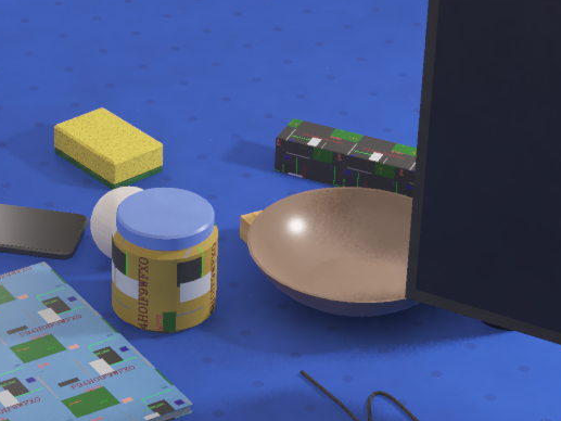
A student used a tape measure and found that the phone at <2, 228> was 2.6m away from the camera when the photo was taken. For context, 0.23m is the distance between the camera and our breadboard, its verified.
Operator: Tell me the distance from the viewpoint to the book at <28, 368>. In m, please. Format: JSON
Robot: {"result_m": 2.37}
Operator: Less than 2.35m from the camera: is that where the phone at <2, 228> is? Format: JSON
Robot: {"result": false}
